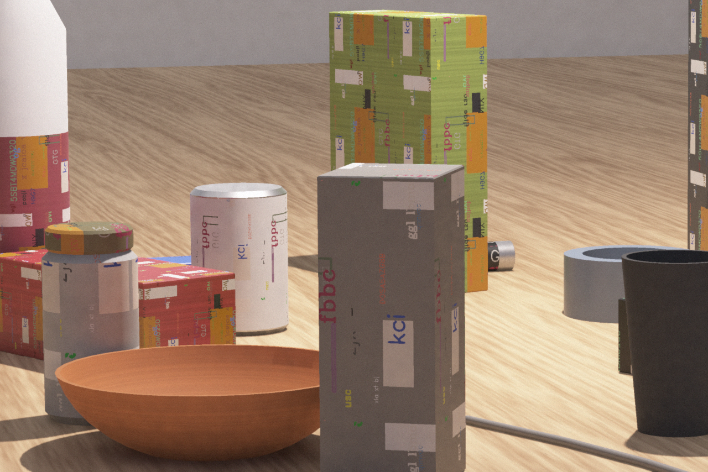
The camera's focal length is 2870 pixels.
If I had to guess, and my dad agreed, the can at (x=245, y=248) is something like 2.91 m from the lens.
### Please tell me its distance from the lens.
Approximately 2.16 m.

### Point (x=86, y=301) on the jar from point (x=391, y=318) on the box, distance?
Approximately 0.28 m.

